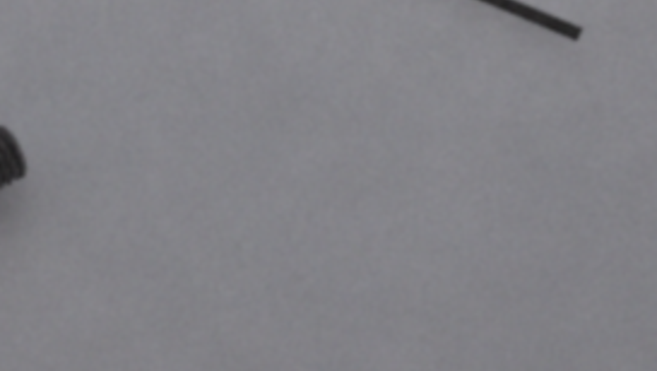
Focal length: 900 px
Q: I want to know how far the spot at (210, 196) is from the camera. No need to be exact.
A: approx. 31 cm
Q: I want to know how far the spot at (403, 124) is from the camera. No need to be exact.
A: approx. 35 cm
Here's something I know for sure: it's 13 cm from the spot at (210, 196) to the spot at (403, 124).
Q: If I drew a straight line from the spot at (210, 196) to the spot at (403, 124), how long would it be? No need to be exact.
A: 13 cm
